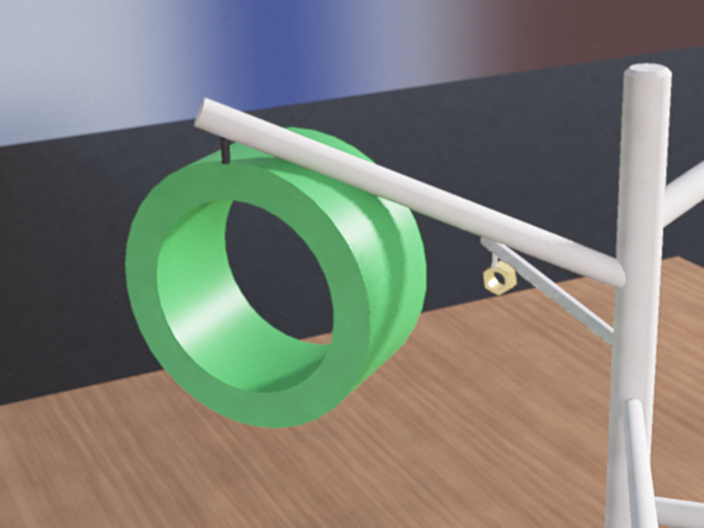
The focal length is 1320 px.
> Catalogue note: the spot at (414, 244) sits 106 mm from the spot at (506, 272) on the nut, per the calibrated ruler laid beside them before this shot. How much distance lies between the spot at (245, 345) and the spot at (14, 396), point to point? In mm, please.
2169 mm
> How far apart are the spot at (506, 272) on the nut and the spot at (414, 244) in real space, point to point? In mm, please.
106 mm
